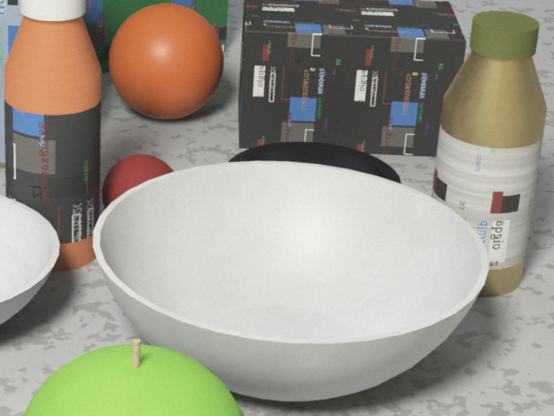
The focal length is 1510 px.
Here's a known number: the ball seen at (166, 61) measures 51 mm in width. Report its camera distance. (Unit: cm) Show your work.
True span ≈ 5.1 cm (your figure)
Opposite edges: (109, 61), (223, 61)
Span in the image = 223 - 109 = 114 px
Distance = focal length × true span / span in the image = 1510 × 5.1 / 114 = 67.6 cm
